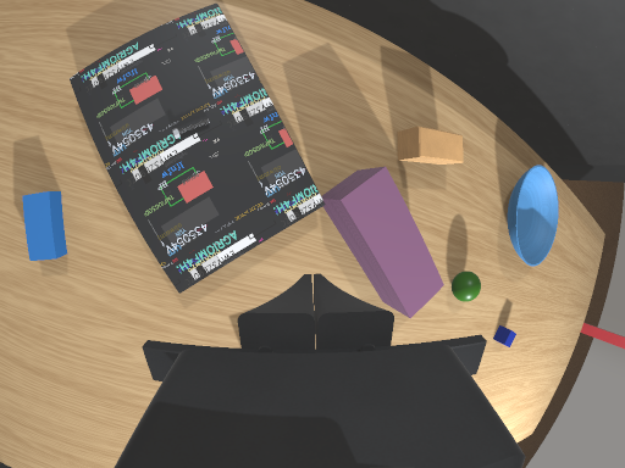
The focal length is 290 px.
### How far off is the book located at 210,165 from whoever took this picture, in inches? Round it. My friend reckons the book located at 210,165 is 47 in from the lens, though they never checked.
9 in.

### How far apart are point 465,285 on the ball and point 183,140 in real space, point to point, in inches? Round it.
14 in.

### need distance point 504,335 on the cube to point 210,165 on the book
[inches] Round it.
21 in.

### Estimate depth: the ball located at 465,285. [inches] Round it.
14 in.

